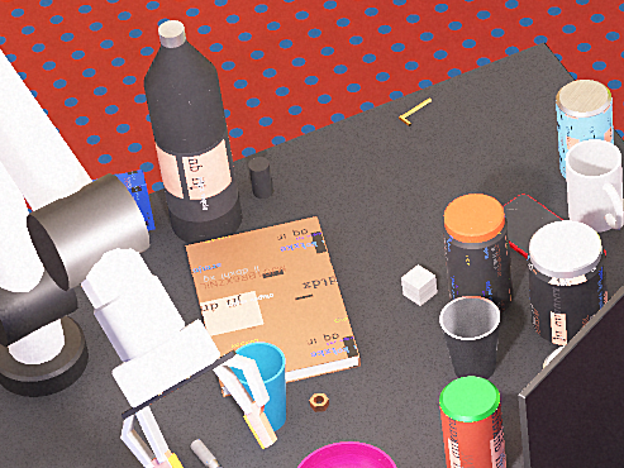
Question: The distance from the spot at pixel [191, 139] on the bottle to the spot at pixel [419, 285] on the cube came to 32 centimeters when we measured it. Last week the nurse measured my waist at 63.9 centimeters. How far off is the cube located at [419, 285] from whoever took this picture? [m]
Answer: 3.42

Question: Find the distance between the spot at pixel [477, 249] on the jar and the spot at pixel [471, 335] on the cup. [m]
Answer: 0.11

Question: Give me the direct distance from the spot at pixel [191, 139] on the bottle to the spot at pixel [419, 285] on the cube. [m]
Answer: 0.32

